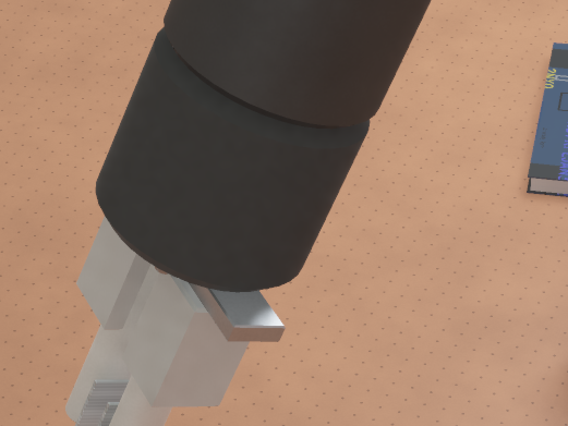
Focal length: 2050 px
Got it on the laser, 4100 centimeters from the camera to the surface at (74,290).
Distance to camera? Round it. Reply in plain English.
I think there's been a mix-up: it looks like 111 centimeters, not 4100 centimeters.
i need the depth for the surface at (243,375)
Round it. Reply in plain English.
Somewhere near 104 centimeters.
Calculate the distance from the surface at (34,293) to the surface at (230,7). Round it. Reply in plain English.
It's about 58 centimeters.
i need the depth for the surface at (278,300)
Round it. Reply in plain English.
It's roughly 110 centimeters from the lens.
